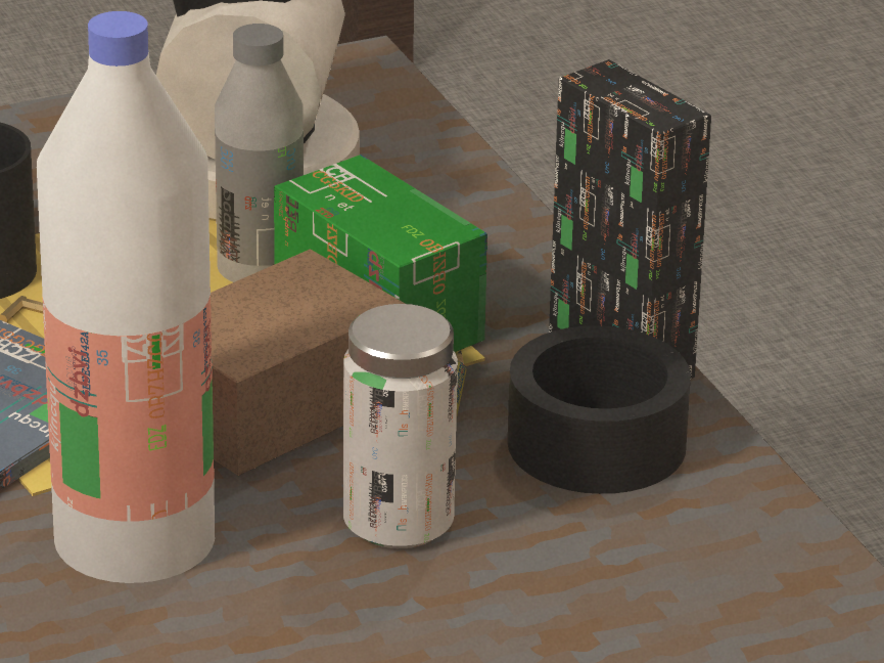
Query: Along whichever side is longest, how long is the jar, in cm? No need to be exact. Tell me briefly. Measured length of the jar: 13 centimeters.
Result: 13 centimeters.
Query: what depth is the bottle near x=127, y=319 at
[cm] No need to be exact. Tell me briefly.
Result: That's 181 centimeters.
